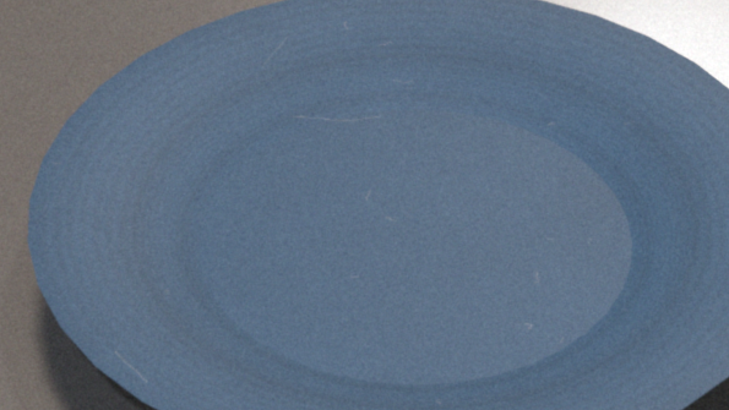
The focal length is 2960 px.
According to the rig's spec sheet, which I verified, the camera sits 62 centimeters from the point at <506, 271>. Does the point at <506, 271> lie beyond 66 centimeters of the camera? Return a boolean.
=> false
